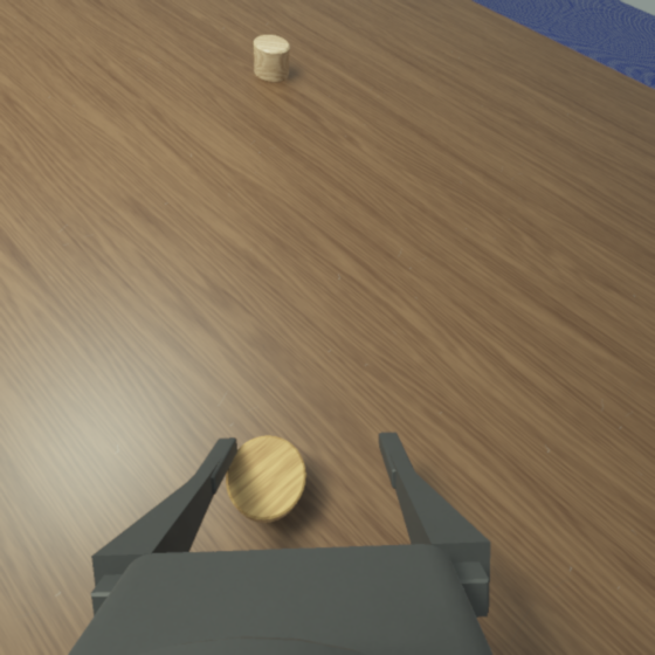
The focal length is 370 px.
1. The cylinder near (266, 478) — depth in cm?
16.1
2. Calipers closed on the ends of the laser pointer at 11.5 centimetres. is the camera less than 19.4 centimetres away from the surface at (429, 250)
no
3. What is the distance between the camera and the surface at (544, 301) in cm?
26.8
